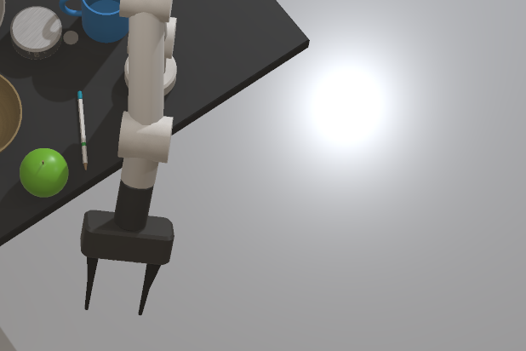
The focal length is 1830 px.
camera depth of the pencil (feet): 9.7
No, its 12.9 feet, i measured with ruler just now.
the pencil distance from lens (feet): 12.9
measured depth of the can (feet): 13.1
